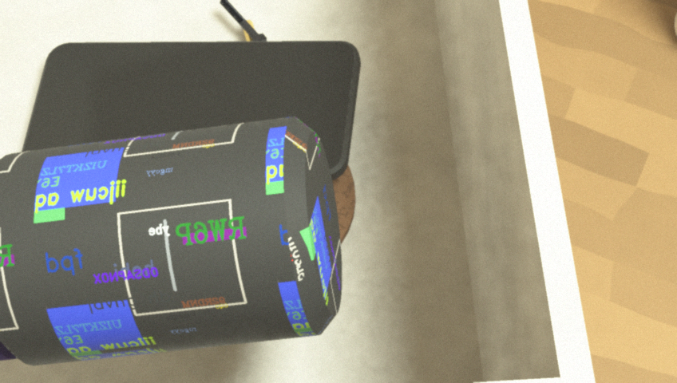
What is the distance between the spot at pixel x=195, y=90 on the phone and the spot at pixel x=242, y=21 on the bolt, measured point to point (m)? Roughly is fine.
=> 0.05 metres
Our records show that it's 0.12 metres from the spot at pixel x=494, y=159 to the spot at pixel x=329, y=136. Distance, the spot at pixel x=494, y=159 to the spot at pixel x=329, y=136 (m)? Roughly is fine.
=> 0.12 metres
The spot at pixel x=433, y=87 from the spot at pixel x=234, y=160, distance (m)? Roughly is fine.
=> 0.21 metres
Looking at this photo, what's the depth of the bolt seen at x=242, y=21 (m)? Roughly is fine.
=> 0.64 metres
